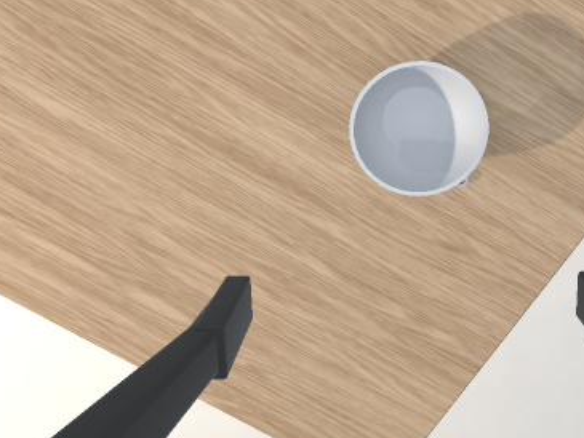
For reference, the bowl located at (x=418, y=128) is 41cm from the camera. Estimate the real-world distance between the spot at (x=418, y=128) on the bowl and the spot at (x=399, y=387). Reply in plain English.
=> I get 22cm.
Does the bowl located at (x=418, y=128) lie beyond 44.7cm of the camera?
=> nope
